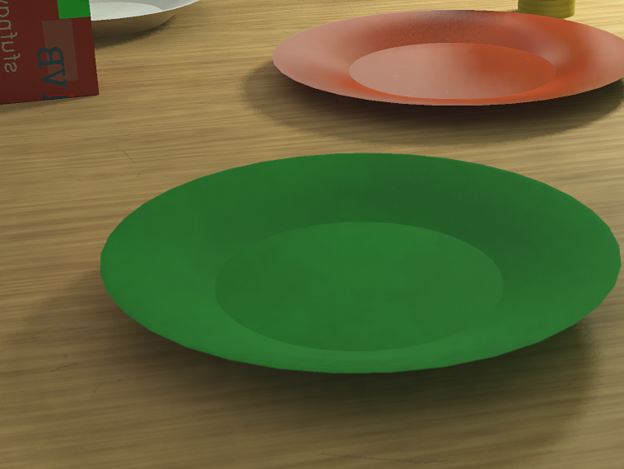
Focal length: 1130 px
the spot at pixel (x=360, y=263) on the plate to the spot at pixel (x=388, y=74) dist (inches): 11.3
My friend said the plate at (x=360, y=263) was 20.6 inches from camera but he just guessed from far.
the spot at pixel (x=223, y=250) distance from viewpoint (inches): 19.6
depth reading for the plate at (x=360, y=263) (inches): 19.1
